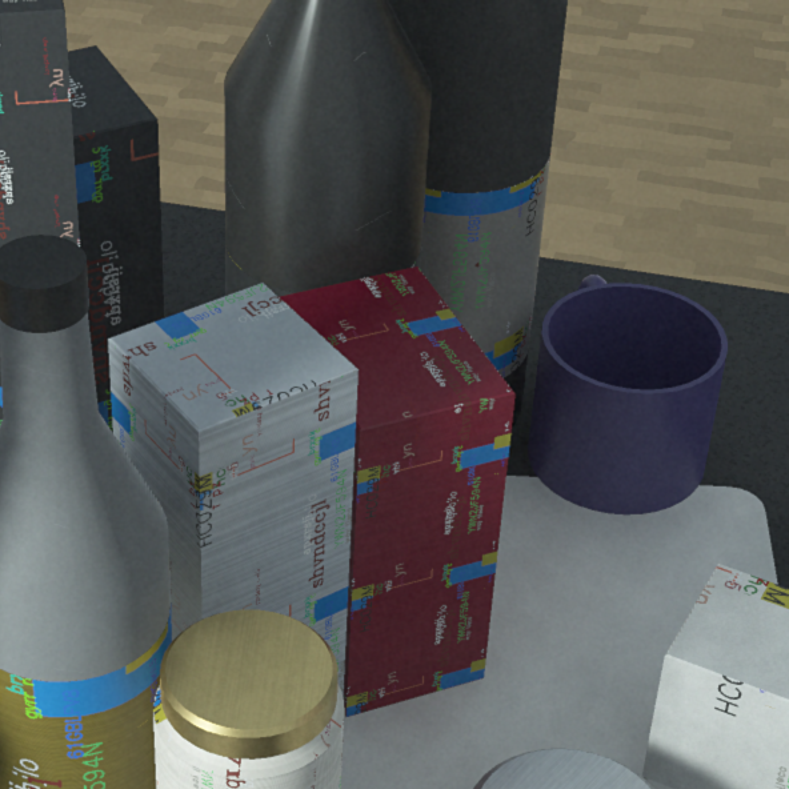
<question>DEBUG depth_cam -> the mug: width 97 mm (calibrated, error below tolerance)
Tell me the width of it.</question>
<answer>97 mm</answer>
